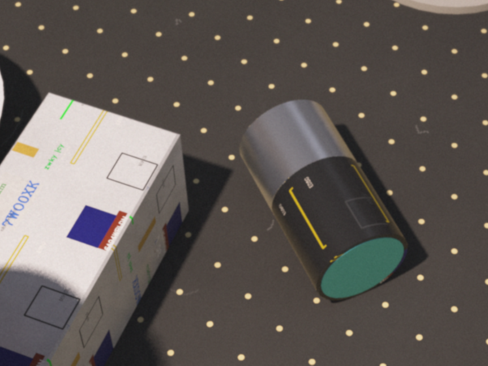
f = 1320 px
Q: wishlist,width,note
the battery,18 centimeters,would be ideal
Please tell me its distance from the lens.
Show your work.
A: Physical size ≈ 3.2 cm
Opposite edges: (278, 223), (364, 174)
Size in pixels = √((364 - 278)² + (223 - 174)²) = 99 px
Distance = focal length · physical size / size in pixels = 1320 · 3.2 / 99 = 42.7 cm
